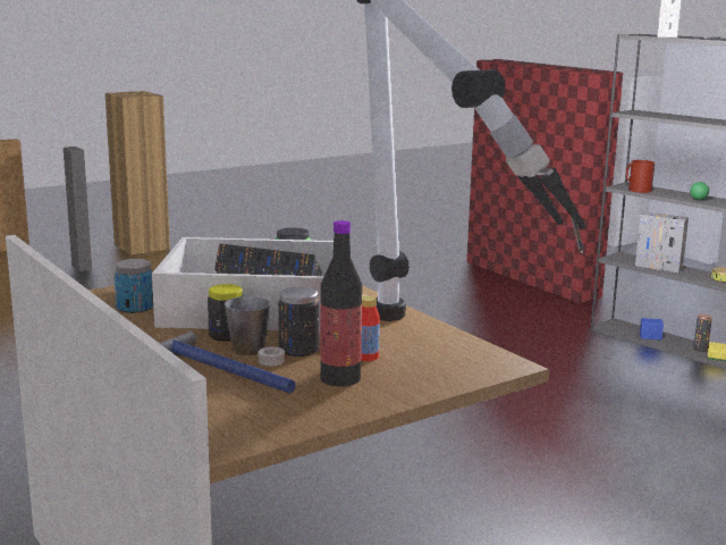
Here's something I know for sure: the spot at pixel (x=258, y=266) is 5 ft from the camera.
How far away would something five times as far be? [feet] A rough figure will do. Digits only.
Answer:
25
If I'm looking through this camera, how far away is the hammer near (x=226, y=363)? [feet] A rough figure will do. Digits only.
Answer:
4
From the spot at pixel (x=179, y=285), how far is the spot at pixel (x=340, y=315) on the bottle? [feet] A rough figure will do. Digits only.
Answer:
1
